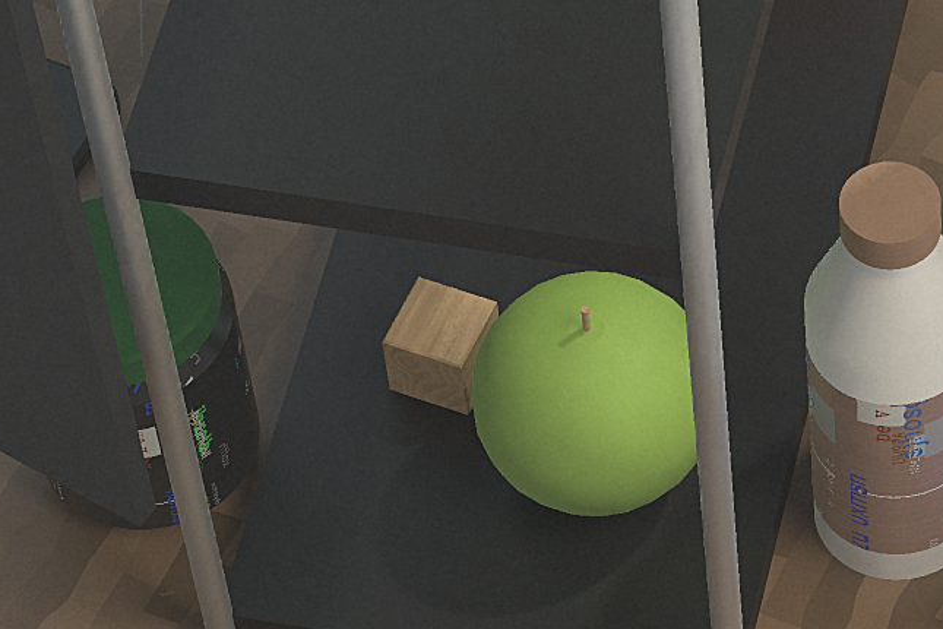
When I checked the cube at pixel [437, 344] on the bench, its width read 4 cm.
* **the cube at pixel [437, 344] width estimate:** 4 cm
